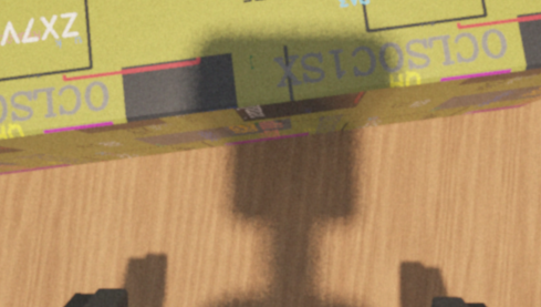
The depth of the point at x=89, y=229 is 6.3 in.
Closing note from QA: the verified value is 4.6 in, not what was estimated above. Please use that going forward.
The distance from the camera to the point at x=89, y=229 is 4.6 in.
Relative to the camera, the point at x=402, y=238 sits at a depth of 4.4 in.
